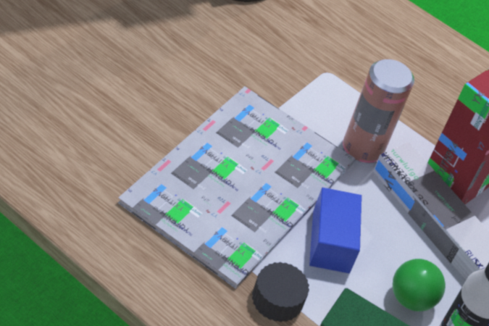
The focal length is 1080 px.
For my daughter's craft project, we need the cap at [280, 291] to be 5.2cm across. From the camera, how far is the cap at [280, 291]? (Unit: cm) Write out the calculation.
Physical span ~ 5.5 cm
Edge pixels: (255, 283), (305, 300)
Apparent span = sqrt((305 - 255)**2 + (300 - 283)**2) = 53 px
Distance from the camera = focal length * physical span / apparent span = 1080 * 5.5 / 53 = 112.1 cm
